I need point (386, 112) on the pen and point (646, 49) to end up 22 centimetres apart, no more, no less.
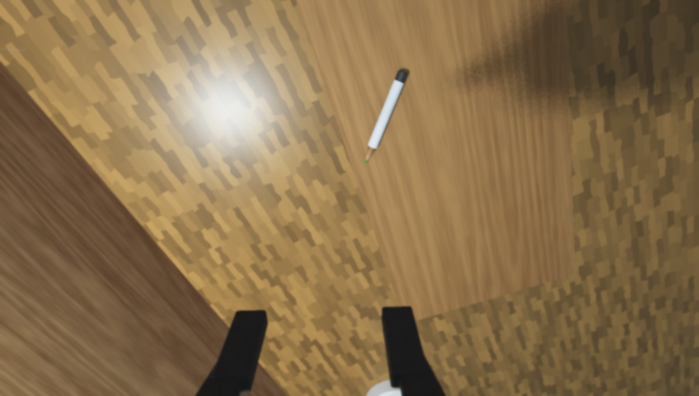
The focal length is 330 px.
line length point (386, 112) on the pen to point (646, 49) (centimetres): 29
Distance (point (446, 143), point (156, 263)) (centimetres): 61
